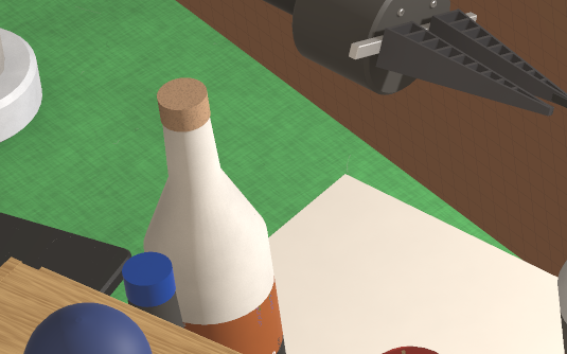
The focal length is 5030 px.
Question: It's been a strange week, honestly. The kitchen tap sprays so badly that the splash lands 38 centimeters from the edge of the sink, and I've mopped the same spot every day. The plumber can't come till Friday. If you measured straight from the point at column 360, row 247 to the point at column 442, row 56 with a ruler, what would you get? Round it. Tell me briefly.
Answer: My estimate is 30 centimeters.

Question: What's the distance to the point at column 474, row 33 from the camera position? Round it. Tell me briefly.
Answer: Looks like 310 centimeters.

